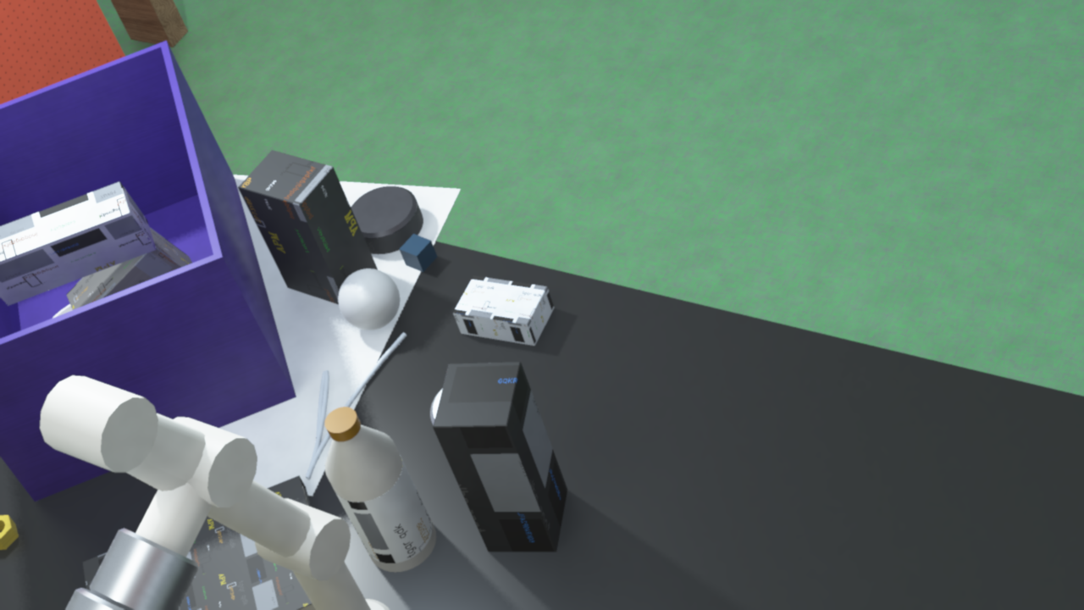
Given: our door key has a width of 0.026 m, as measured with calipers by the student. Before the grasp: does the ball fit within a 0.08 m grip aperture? Yes
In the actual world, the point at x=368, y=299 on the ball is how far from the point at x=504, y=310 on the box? ~0.15 m
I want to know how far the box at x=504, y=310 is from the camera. ~1.77 m
